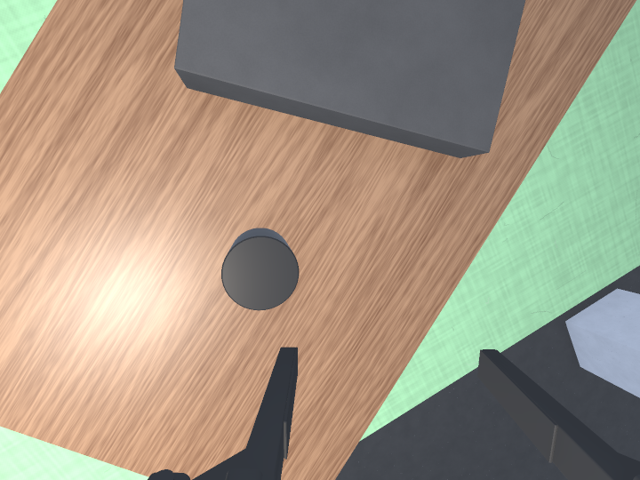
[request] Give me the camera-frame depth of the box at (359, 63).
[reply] about 20 cm
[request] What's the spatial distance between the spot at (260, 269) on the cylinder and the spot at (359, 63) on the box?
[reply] about 15 cm
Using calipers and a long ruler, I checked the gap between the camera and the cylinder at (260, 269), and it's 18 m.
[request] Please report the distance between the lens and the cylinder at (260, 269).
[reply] I think there's been a mix-up: it looks like 18 cm, not 18 m.
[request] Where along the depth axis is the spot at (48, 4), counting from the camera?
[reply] about 19 cm
